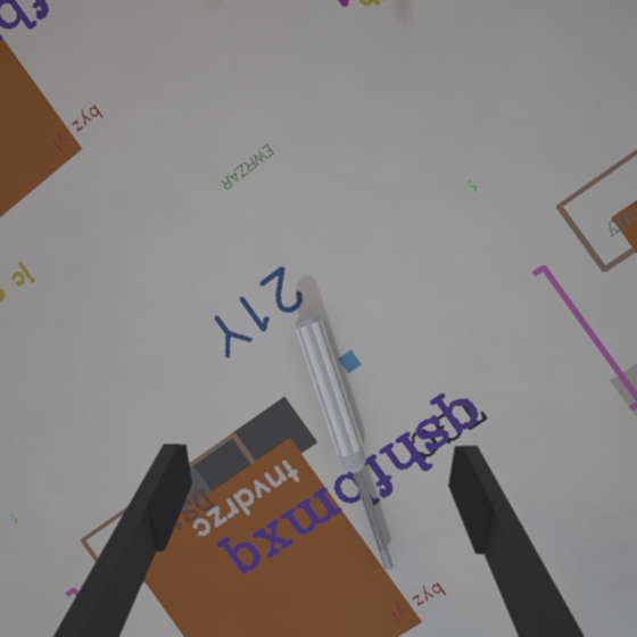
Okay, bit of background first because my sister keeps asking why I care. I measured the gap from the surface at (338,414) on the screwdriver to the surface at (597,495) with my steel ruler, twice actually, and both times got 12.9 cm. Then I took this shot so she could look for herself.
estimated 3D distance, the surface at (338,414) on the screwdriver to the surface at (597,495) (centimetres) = 12.9
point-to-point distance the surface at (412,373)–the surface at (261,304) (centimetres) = 8.1
